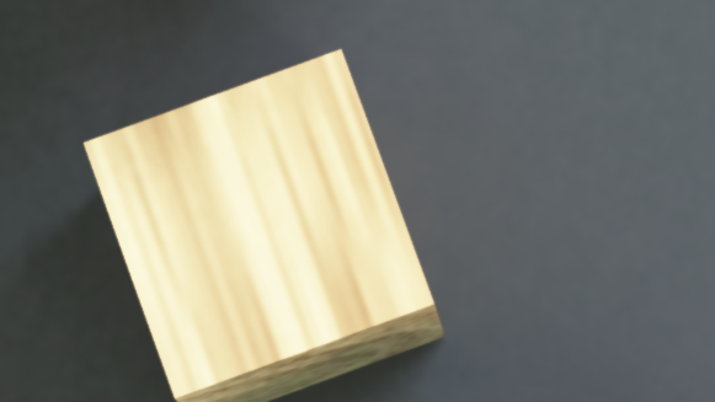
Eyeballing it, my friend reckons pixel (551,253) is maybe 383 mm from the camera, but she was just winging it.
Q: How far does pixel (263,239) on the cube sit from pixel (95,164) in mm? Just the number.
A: 19
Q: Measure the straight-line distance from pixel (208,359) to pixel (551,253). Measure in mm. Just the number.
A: 47
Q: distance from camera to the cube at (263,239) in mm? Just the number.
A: 590
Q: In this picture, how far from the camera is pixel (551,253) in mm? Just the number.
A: 616
